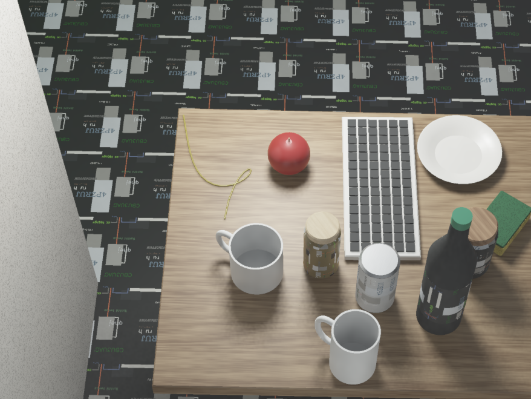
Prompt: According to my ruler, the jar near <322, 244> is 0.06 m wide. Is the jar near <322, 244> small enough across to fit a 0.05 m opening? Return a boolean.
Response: False

